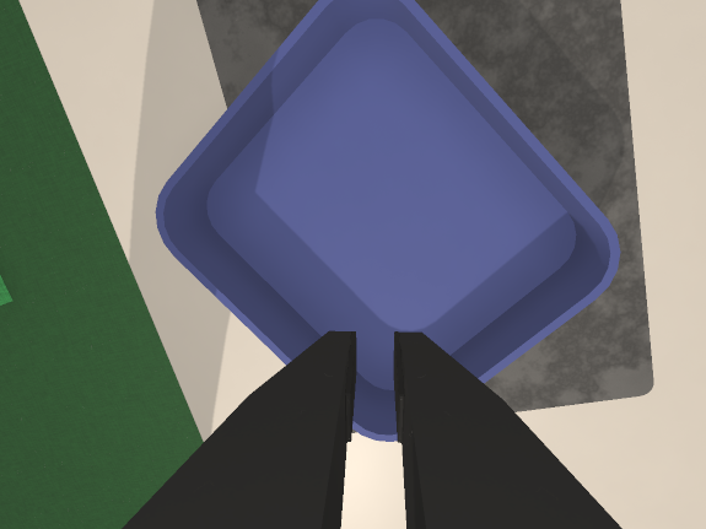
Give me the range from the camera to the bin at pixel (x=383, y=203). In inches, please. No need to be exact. 13
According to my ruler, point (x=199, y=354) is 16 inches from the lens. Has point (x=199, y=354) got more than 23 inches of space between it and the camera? No.
